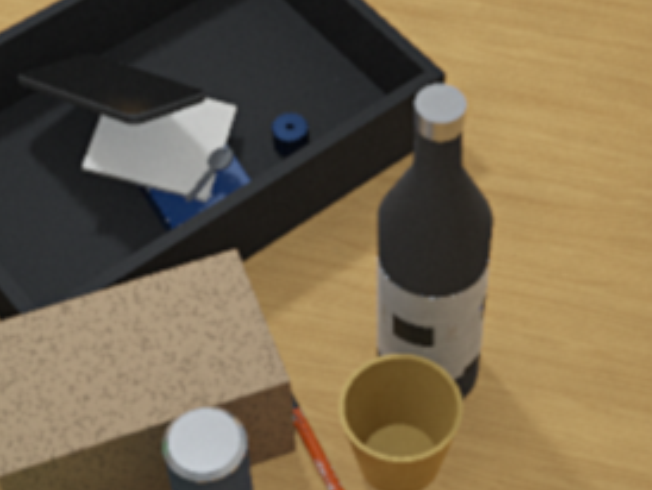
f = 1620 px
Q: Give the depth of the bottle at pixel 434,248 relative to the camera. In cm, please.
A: 102.7 cm
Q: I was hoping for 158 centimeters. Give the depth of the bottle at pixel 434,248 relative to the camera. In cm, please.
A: 102.7 cm
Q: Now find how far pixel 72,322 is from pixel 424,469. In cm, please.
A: 26.2 cm
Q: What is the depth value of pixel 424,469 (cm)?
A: 110.4 cm
